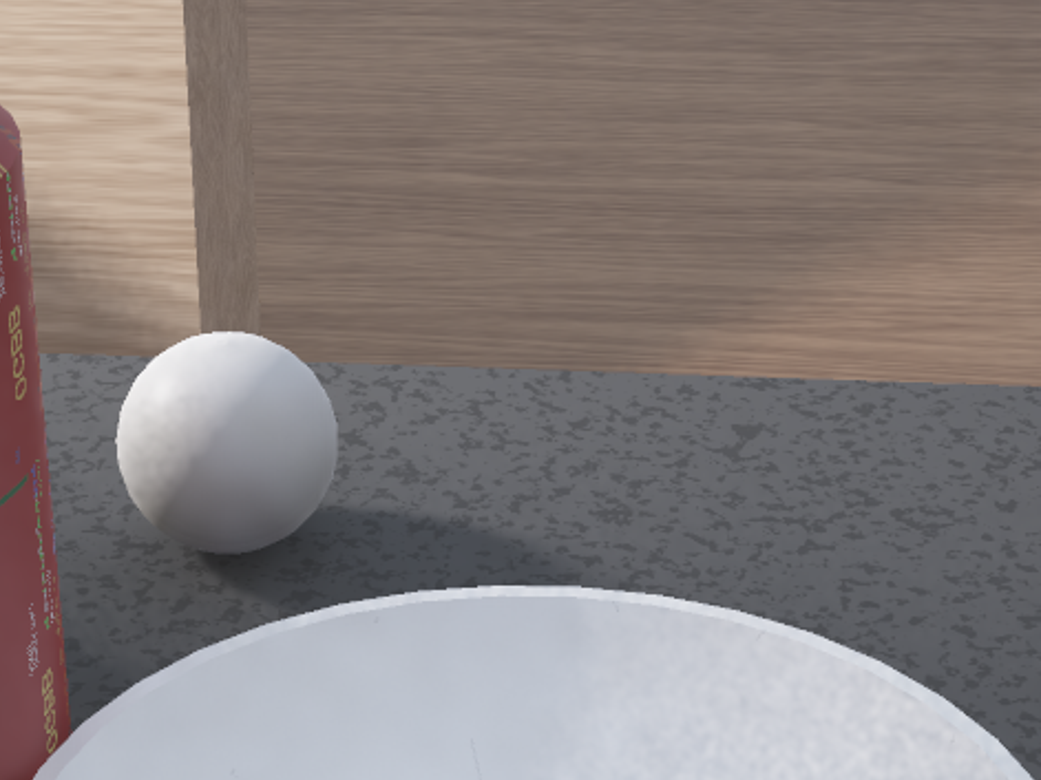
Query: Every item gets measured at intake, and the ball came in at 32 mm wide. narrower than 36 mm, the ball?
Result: yes
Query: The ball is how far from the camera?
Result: about 399 mm
